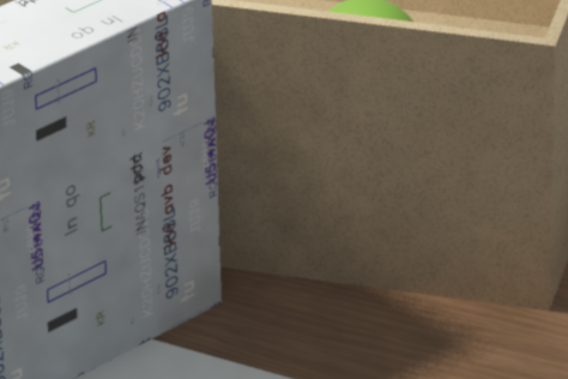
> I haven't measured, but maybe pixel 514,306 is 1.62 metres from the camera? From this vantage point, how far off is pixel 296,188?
around 2.21 metres
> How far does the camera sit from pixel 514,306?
around 2.21 metres
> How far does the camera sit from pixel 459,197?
around 2.18 metres
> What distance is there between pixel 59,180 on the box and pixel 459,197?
around 0.23 metres
